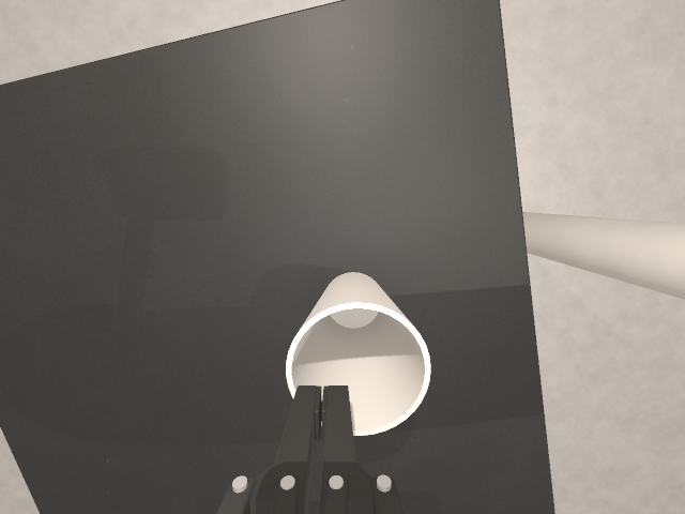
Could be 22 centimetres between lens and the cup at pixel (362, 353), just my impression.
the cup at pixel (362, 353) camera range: 23.3 centimetres
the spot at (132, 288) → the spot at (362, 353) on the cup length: 20.6 centimetres
